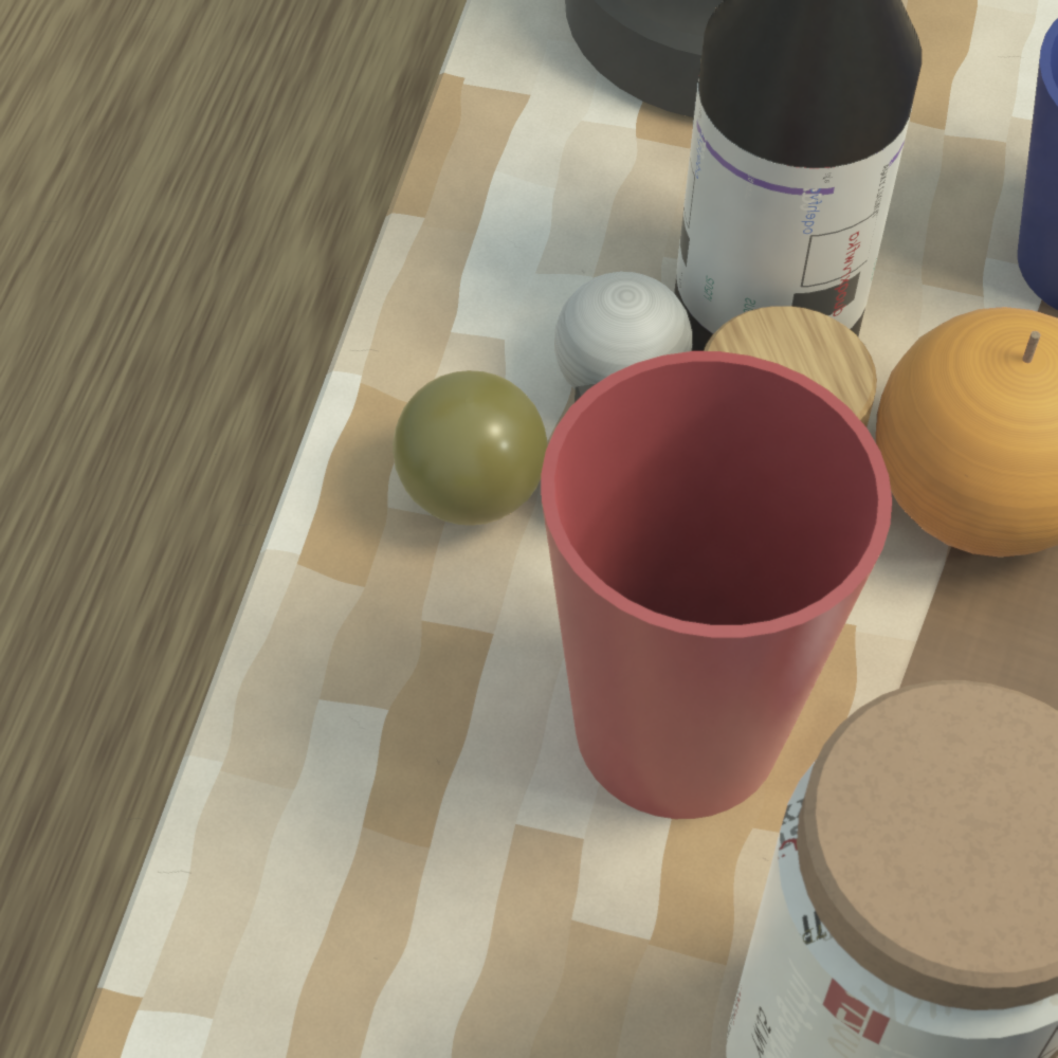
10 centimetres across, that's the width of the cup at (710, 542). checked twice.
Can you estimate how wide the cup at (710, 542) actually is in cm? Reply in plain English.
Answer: Using the given value, 10 centimetres.
